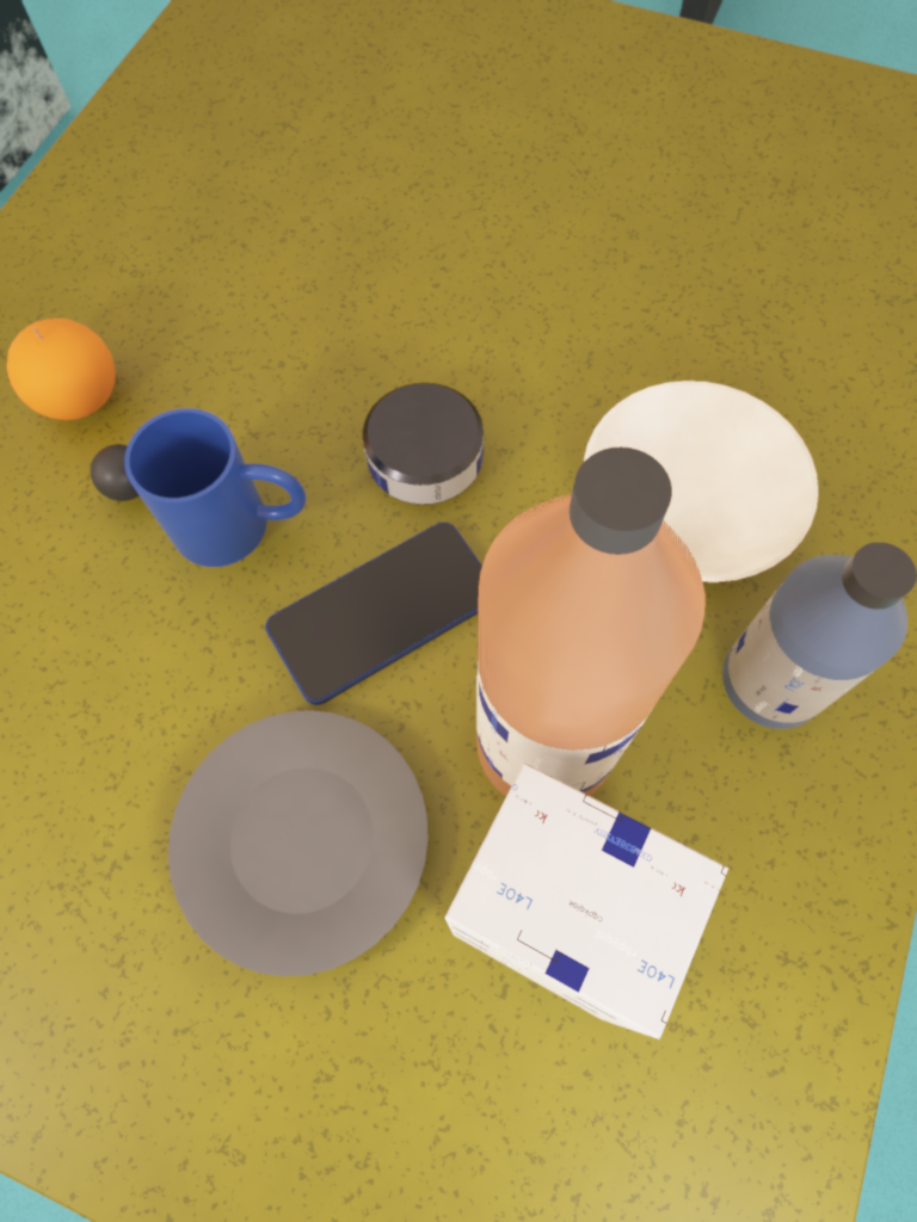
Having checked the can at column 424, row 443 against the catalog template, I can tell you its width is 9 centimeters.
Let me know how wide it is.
9 centimeters
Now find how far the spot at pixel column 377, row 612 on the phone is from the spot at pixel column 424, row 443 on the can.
It comes to 13.4 centimeters.
